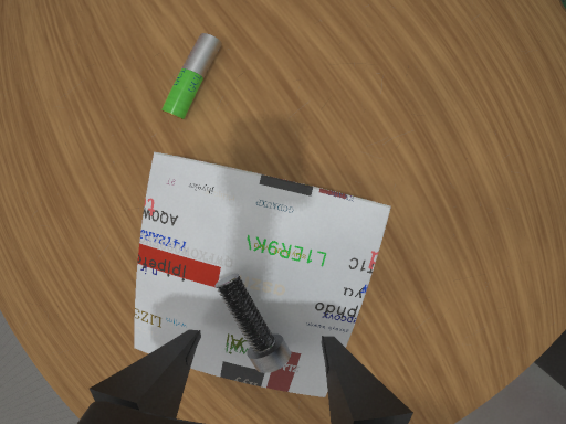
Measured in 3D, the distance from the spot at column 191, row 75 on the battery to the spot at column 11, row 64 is 8.2 inches.
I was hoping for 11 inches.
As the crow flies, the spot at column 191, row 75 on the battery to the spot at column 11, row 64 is 8.2 inches.
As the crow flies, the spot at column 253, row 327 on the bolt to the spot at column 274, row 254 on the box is 1.3 inches.
